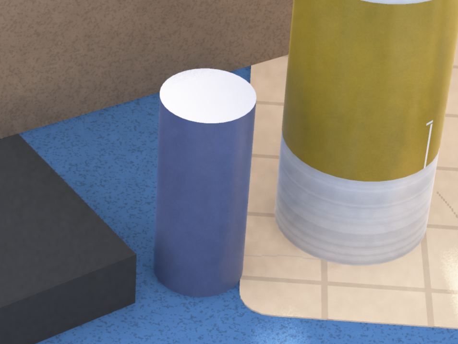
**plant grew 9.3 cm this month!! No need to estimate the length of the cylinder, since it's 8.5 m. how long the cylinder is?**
It looks closer to 8.5 cm, so I'd double-check that 8.5 m.

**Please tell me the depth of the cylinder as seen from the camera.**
57.9 cm

